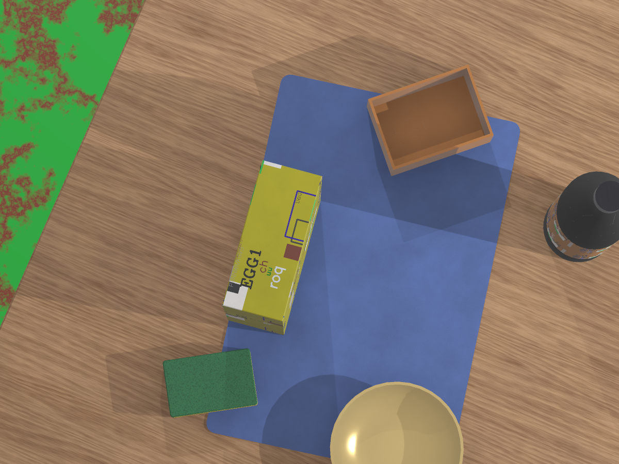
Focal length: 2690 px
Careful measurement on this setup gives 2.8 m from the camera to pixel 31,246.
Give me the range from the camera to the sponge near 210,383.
2.23 m
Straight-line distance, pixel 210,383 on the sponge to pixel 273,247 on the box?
0.19 m
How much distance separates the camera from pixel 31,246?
2.8 m
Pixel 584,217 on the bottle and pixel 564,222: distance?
0.03 m
